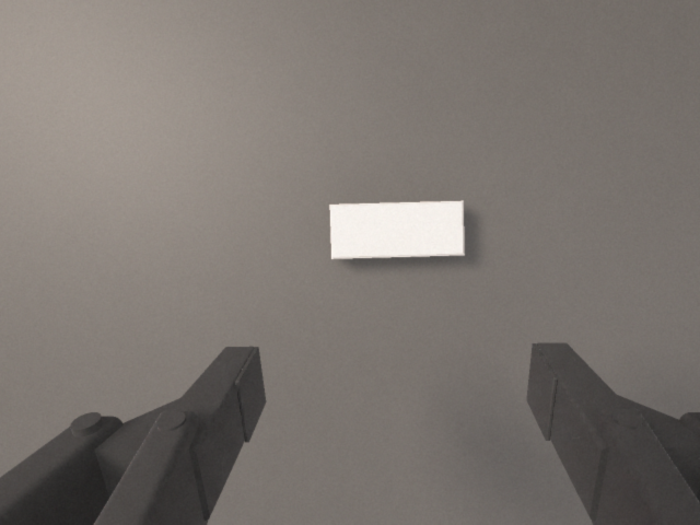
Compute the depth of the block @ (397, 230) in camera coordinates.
0.194 m

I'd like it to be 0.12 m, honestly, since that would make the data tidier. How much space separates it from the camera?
0.194 m

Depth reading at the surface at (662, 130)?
0.2 m

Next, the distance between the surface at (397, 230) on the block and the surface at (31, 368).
0.192 m

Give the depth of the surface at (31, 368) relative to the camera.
0.223 m

